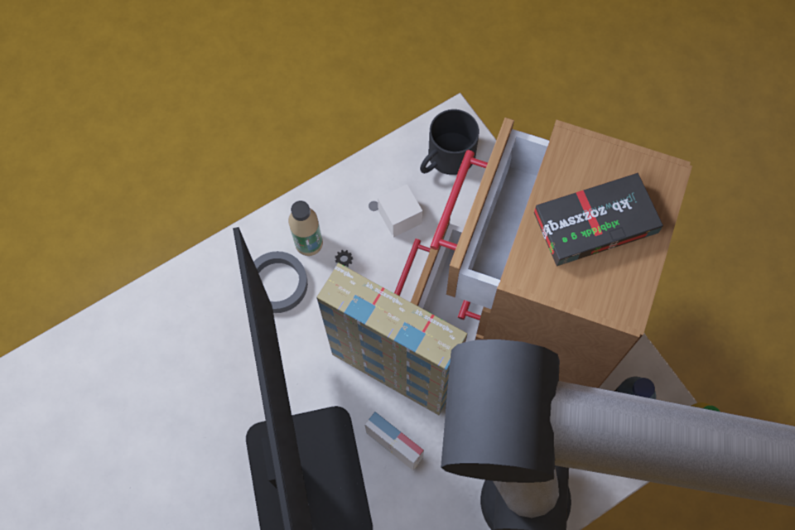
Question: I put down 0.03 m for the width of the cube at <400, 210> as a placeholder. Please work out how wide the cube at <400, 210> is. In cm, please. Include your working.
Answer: Distance from the camera ≈ 159.8 cm
Endpoints: (382, 219), (416, 202)
Span in pixels = √((416 − 382)² + (219 − 202)²) = 38 px
Focal length ≈ 960 px
Real span = distance from the camera × span in pixels / focal length = 159.8 × 38 / 960 = 6.3 cm
